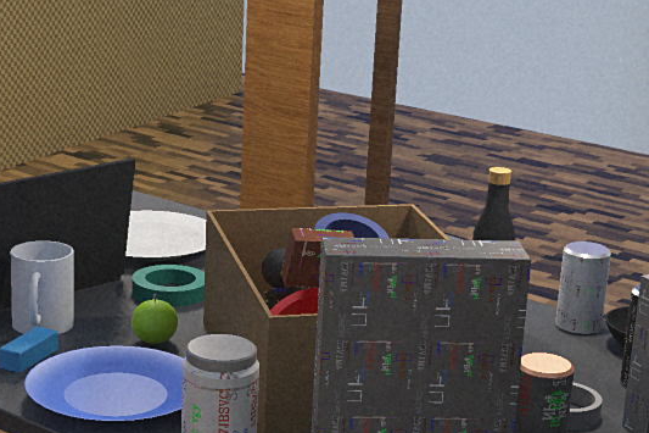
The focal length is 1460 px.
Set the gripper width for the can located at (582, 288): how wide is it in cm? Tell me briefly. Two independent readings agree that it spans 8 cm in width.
No need to estimate: it's 8 cm.
